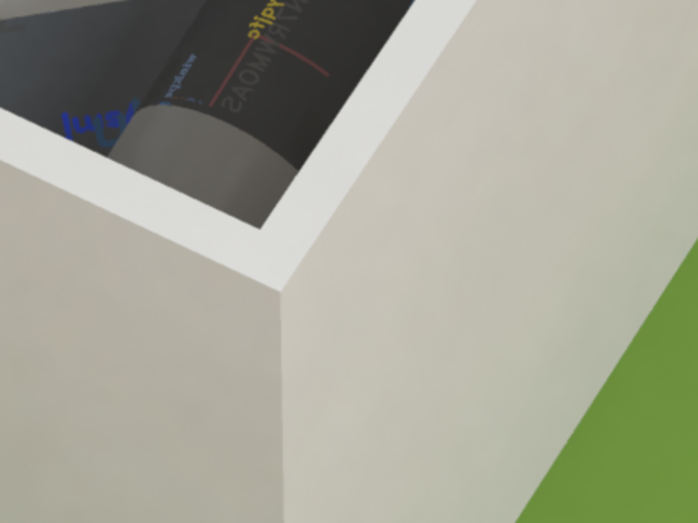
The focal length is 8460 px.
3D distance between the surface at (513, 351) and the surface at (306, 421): 0.12 m
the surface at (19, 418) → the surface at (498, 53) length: 0.12 m
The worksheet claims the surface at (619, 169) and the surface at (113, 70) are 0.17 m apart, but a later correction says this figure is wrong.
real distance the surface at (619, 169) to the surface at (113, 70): 0.11 m
